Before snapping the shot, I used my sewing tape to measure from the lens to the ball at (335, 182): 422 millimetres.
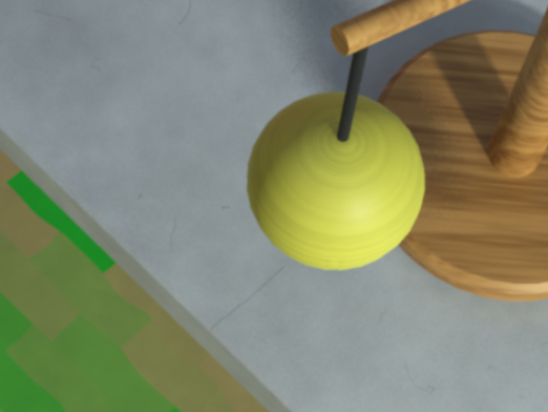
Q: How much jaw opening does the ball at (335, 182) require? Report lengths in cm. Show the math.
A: Depth = 42.2 cm (your figure)
Endpoints: (272, 117), (398, 243)
Size in the image = sqrt((398 - 272)**2 + (243 - 117)**2) = 178 px
Focal length ~ 1360 px
Physical size = depth * size in the image / focal length = 42.2 * 178 / 1360 = 5.5 cm
